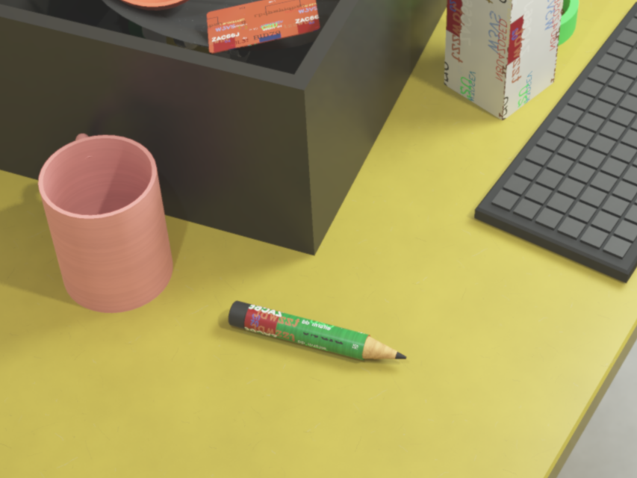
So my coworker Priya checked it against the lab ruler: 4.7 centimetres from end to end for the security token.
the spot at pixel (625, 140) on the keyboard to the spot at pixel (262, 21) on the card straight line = 30.8 centimetres
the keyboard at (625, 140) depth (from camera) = 113.1 centimetres
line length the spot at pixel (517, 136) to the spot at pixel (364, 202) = 14.7 centimetres
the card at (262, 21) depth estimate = 108.6 centimetres
